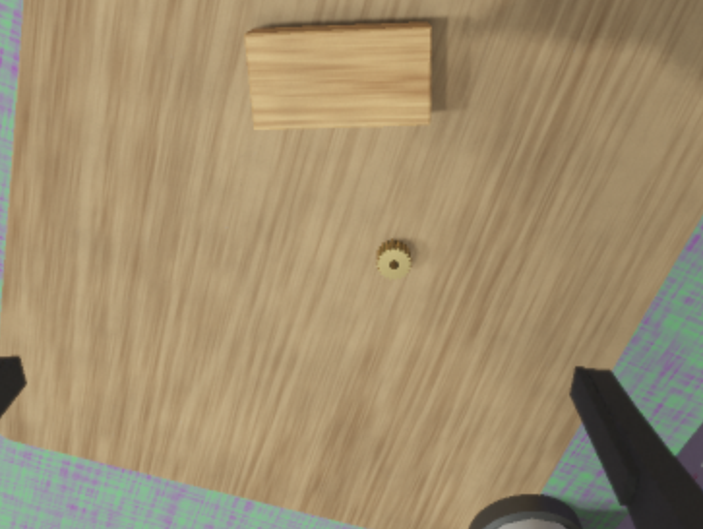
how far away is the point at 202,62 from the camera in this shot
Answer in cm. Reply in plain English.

Seen from the camera, the point at 202,62 lies at a depth of 36.2 cm.

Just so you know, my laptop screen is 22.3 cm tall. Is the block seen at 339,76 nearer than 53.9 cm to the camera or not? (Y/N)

Y

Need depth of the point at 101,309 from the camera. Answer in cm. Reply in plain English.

Measured from the camera, the point at 101,309 is 43.2 cm away.

